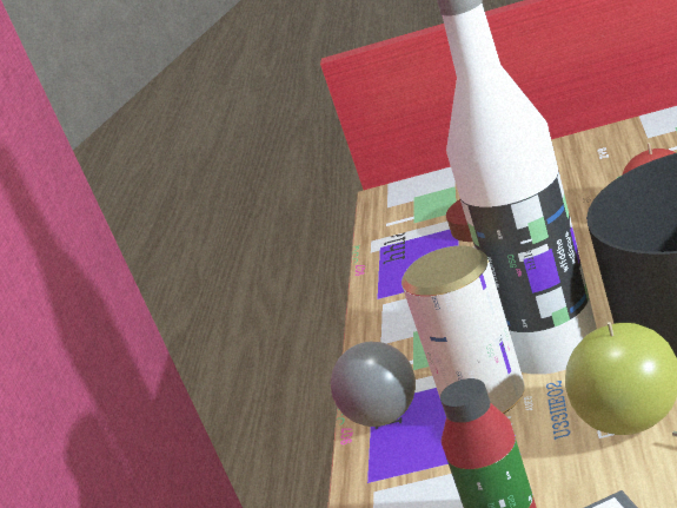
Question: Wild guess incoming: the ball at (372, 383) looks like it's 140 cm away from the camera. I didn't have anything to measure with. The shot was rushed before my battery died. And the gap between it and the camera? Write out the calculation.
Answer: Physical size ≈ 6.4 cm
Edge pixels: (331, 384), (415, 384)
Size in pixels = 415 - 331 = 84 px
Focal length ≈ 1250 px
Distance = focal length * physical size / size in pixels = 1250 * 6.4 / 84 = 95.2 cm
